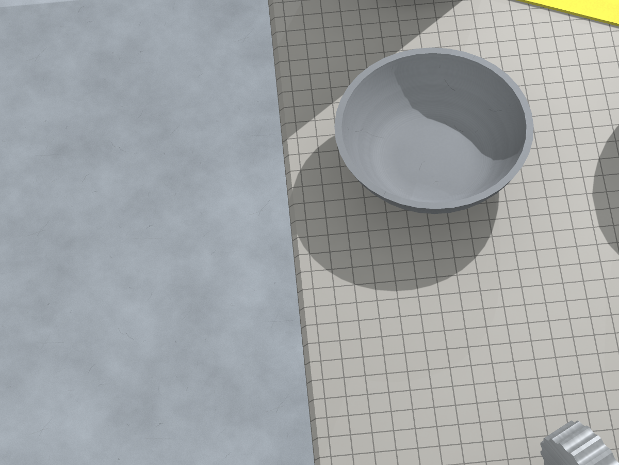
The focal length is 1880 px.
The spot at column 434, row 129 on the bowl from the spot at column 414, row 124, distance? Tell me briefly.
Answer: Roughly 9 millimetres.
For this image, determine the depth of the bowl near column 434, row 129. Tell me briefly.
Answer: About 807 millimetres.
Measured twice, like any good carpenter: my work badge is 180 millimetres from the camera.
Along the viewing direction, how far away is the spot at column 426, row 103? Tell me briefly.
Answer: 810 millimetres from the camera.
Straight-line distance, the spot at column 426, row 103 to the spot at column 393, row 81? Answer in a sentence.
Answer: It comes to 18 millimetres.
